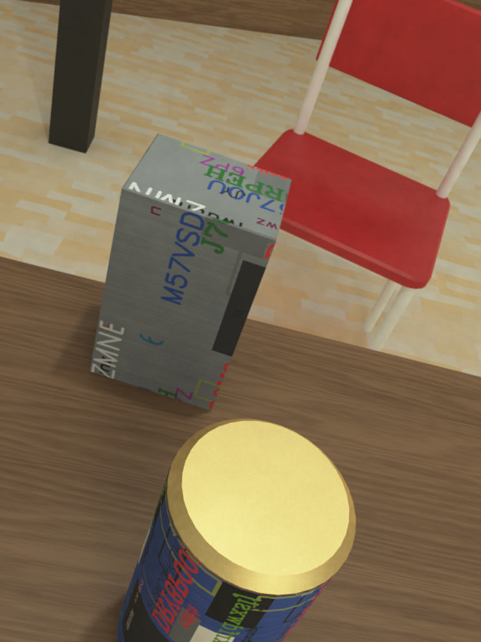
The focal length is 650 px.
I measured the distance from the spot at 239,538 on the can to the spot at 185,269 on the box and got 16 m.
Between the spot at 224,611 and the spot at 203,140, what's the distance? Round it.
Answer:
235 cm.
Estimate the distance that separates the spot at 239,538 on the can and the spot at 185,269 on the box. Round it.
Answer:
Roughly 16 cm. The 16 m figure must have the wrong number or unit.
